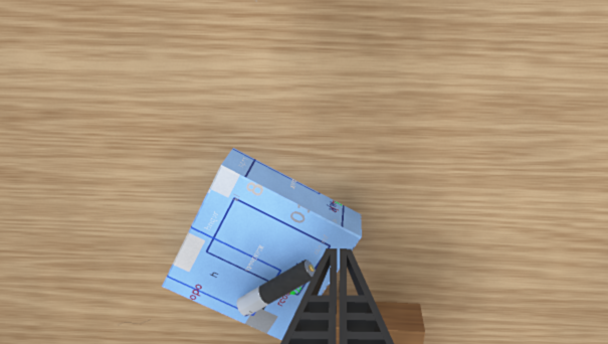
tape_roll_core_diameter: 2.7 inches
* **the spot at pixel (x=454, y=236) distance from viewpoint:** 10 inches
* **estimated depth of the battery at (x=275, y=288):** 9 inches
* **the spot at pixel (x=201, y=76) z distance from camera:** 9 inches
